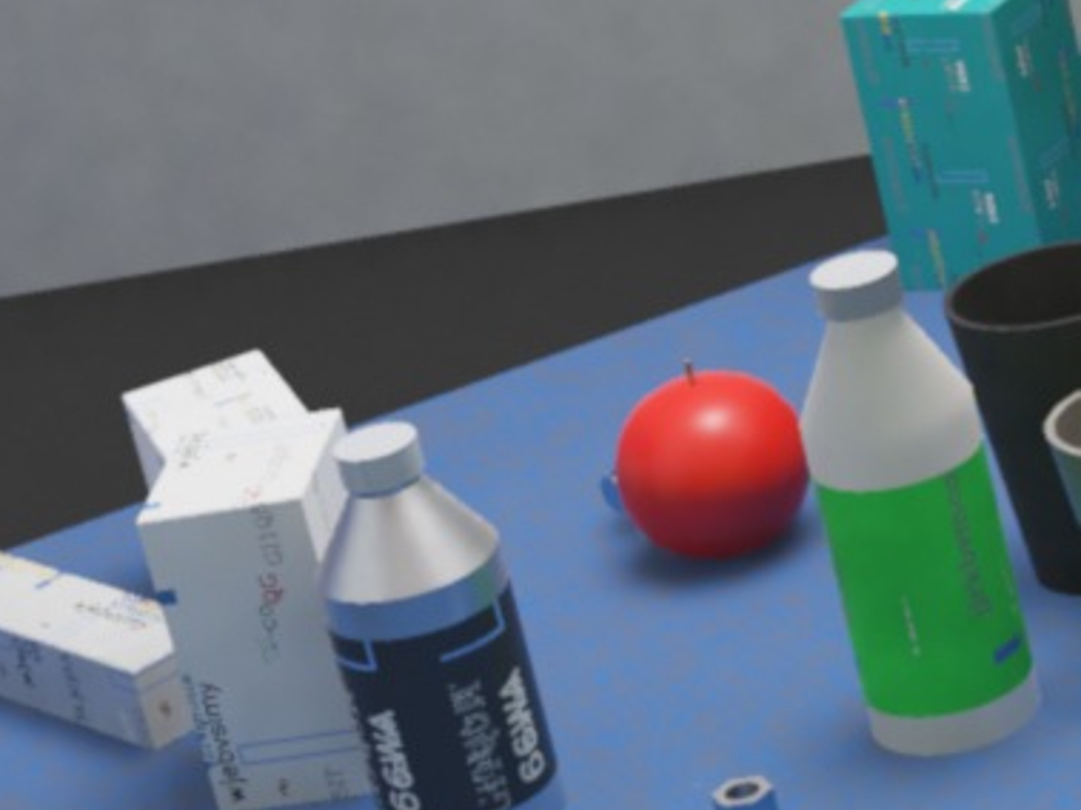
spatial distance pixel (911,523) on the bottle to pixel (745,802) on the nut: 0.11 m
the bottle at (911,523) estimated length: 0.18 m
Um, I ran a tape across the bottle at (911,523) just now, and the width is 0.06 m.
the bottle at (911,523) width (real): 0.06 m
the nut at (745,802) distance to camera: 1.79 m
